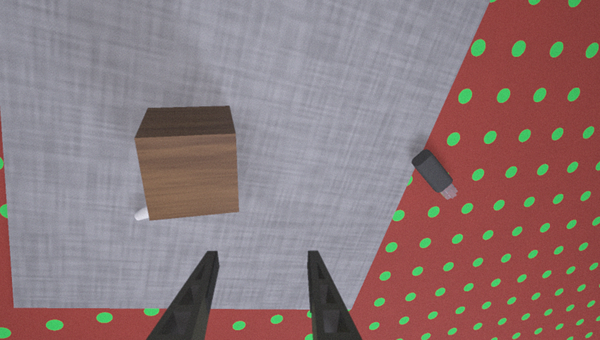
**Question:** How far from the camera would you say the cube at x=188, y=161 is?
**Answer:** 190 mm.

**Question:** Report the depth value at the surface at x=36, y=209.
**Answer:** 234 mm.

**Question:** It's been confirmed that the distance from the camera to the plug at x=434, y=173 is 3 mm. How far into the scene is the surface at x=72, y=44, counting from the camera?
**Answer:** 196 mm.

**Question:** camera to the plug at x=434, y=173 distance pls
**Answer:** Roughly 287 mm. The 3 mm figure must have the wrong number or unit.

